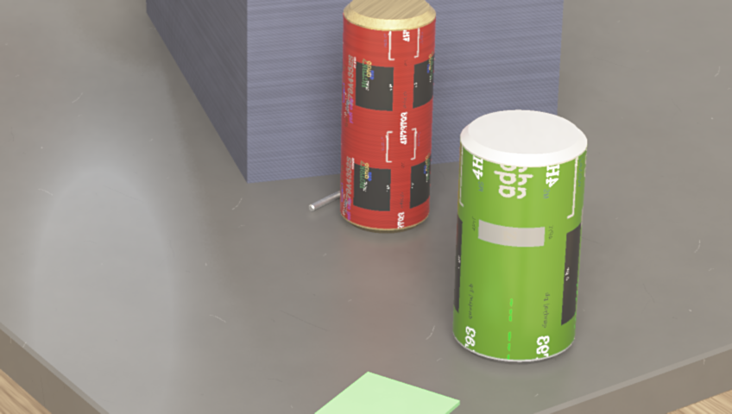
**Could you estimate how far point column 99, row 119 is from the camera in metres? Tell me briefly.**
Close to 1.6 metres.

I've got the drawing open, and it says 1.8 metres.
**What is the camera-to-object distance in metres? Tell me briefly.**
Depth: 1.8 metres.

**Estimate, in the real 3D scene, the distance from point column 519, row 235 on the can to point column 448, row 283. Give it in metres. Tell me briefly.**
I get 0.14 metres.

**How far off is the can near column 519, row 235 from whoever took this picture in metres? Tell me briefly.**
1.44 metres.

